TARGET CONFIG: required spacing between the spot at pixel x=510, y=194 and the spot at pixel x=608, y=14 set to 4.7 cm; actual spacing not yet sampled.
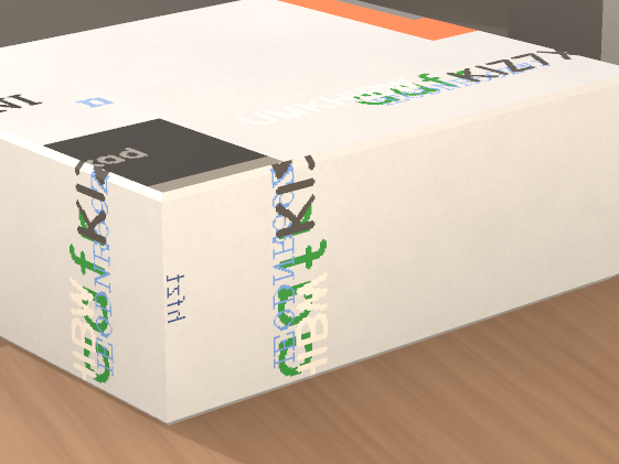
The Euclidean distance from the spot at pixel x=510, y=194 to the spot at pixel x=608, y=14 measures 5 cm.
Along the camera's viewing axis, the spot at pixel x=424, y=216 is 27.4 cm out.
